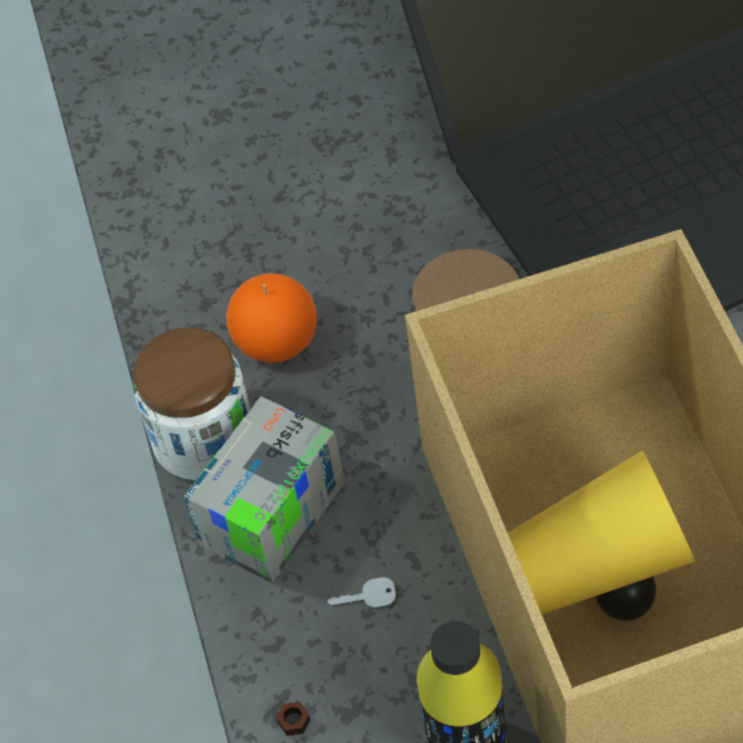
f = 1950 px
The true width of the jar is 7 centimetres.
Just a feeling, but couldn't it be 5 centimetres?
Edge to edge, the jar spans 7 centimetres.
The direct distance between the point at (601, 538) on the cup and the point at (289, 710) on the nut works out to 25 centimetres.
